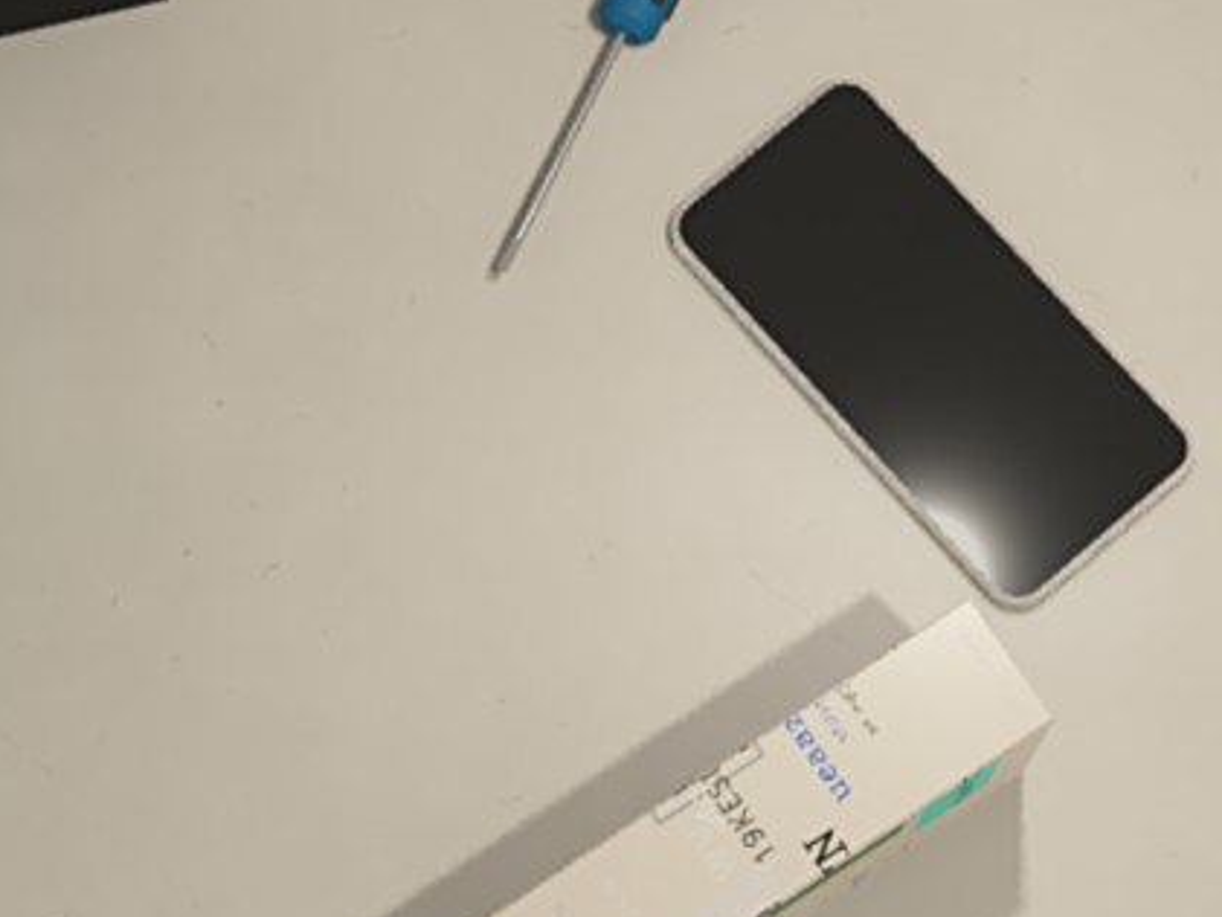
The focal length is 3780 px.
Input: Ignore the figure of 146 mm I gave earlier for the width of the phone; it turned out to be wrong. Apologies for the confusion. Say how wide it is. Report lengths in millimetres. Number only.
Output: 74
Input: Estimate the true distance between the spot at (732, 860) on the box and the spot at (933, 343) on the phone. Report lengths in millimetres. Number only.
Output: 189
